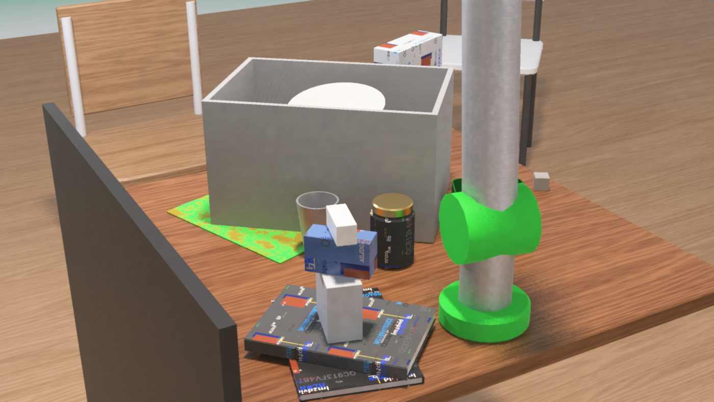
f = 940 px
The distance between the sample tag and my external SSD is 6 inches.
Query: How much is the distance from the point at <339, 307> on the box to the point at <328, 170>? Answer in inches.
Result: 14.5 inches.
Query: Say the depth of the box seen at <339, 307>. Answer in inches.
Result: 47 inches.
